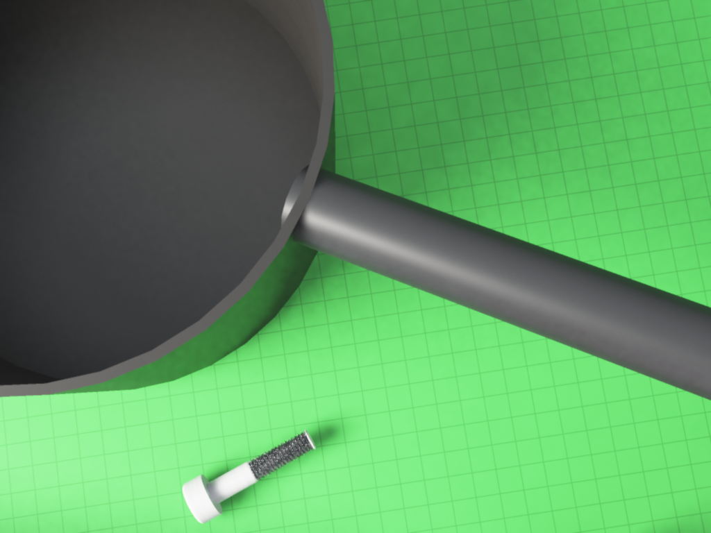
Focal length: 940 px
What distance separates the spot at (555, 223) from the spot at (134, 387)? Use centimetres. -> 16 centimeters
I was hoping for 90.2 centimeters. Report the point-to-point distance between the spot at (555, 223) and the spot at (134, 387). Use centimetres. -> 16 centimeters
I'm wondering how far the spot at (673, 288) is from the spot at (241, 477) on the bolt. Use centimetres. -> 16.8 centimeters
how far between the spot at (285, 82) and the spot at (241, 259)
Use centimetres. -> 6.8 centimeters
